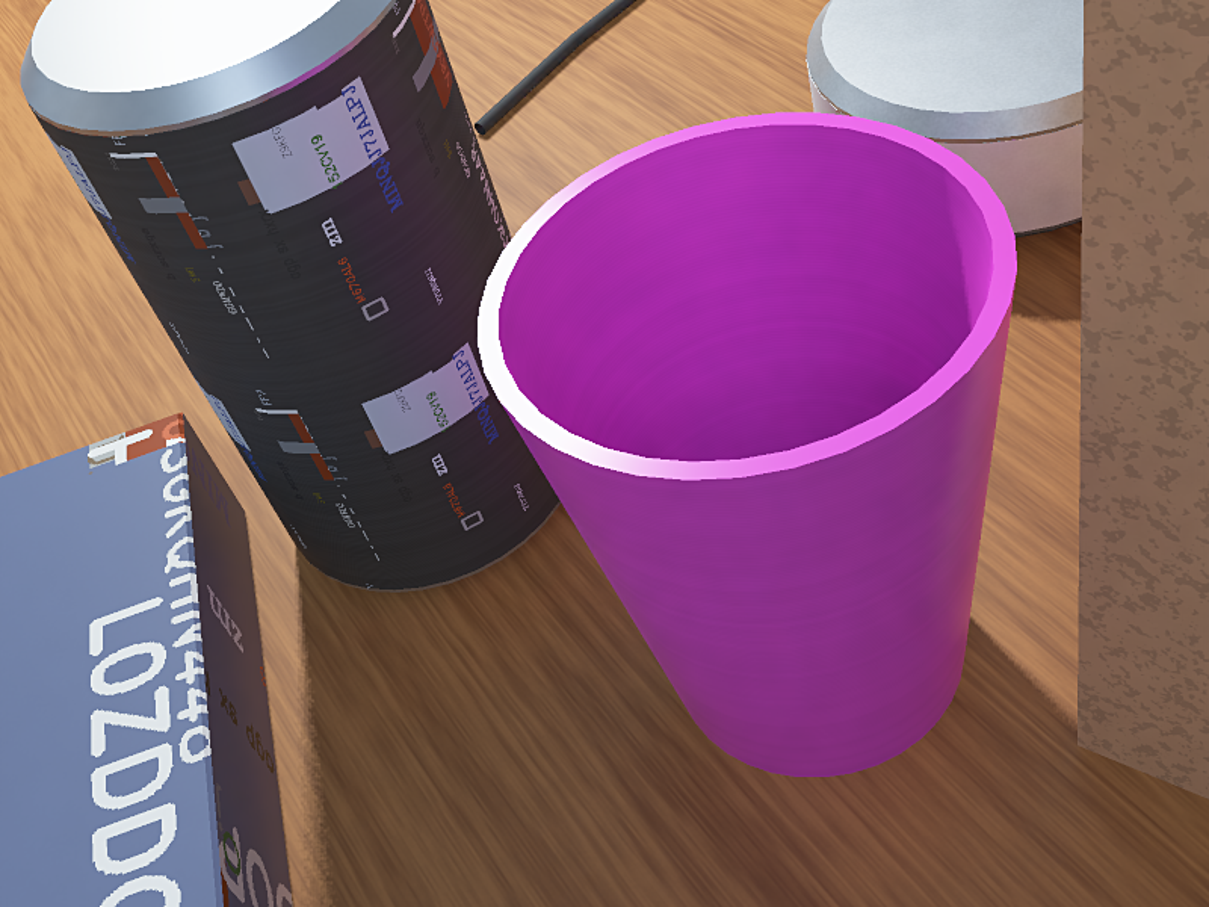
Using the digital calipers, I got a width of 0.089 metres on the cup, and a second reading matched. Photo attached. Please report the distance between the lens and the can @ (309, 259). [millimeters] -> That's 300 mm.
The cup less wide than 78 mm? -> No
